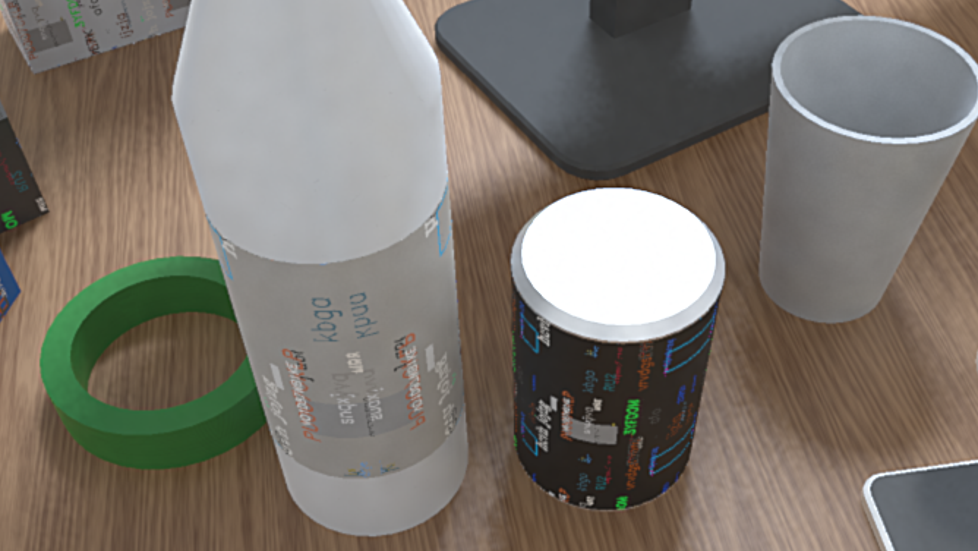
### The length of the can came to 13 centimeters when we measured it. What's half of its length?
6.5 centimeters

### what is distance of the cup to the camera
roughly 46.1 centimeters

